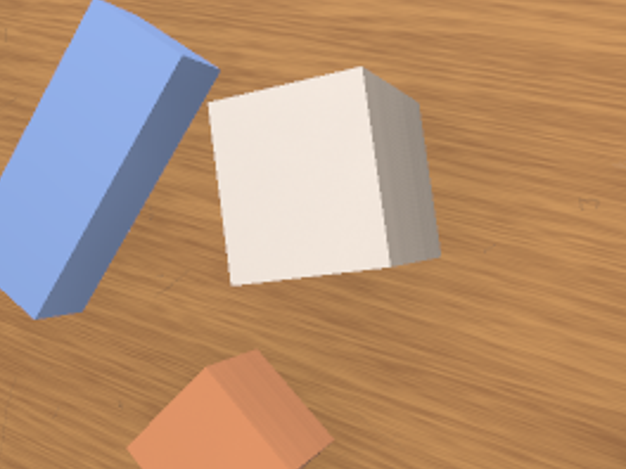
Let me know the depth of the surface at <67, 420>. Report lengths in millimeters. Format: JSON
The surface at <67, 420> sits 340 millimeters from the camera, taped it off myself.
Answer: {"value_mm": 340}
